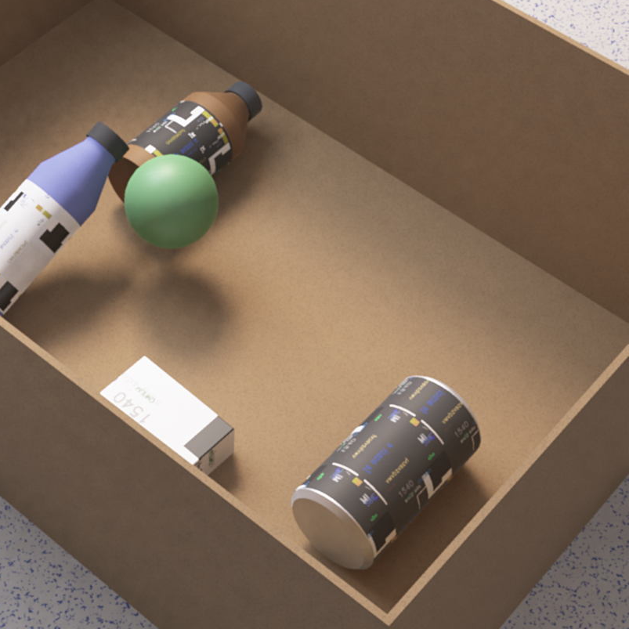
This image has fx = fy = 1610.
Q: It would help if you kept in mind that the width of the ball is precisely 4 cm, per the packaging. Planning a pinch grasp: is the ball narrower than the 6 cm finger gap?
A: Yes.
